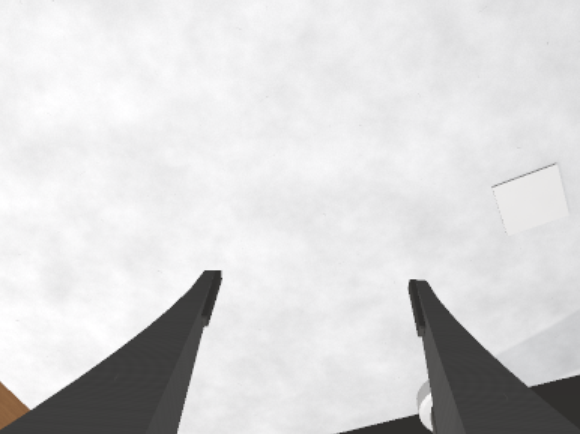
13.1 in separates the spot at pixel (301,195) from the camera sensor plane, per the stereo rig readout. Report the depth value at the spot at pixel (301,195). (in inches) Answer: 13.1
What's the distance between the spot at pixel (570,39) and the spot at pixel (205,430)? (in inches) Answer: 16.2
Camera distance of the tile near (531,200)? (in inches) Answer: 12.7
